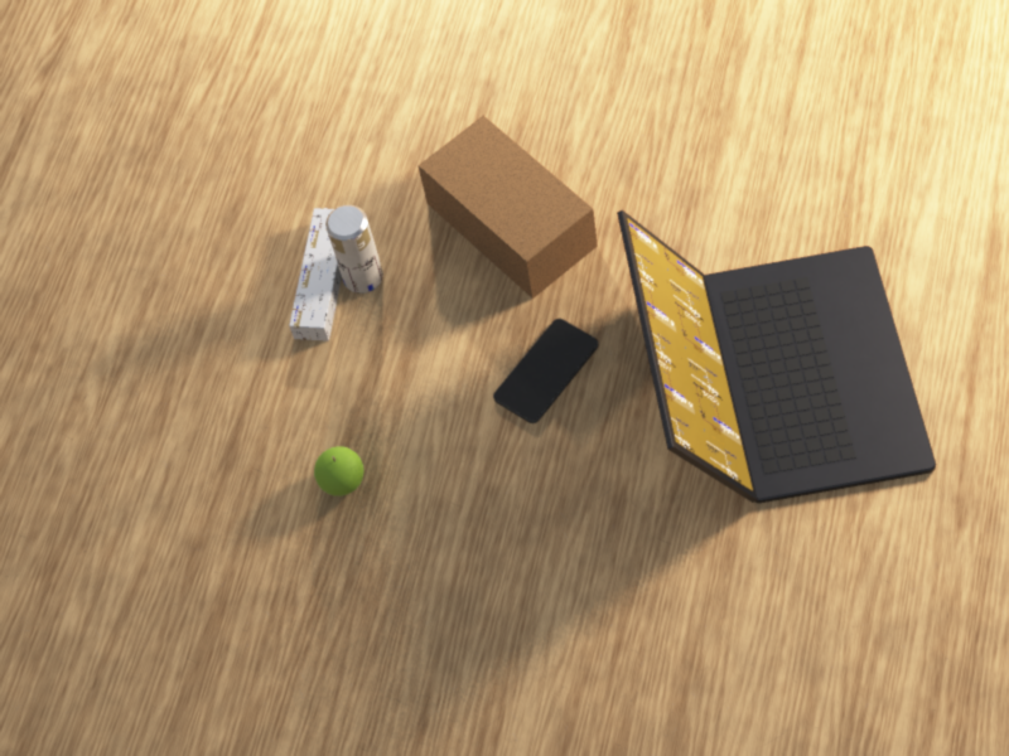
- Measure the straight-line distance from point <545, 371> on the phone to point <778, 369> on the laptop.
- ~0.29 m
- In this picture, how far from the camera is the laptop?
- ~2.36 m
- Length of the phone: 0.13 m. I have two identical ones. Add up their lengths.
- 0.26 m
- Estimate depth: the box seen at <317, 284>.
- ~2.25 m
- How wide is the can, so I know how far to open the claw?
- ~0.05 m
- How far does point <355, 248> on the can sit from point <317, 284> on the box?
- ~0.09 m
